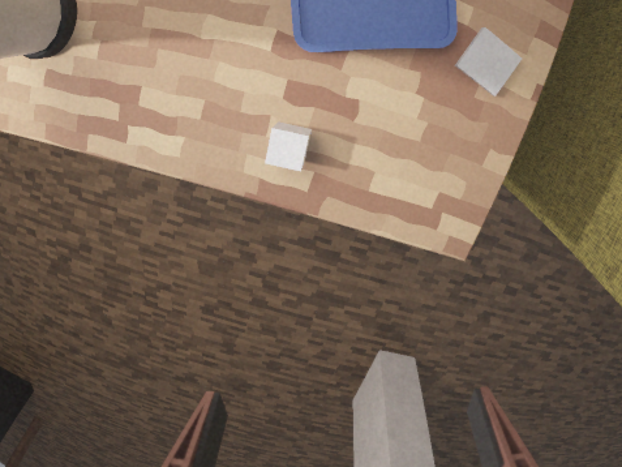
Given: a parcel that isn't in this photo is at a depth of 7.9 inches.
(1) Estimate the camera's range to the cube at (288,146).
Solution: 13.1 inches
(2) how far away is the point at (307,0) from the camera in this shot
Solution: 11.9 inches
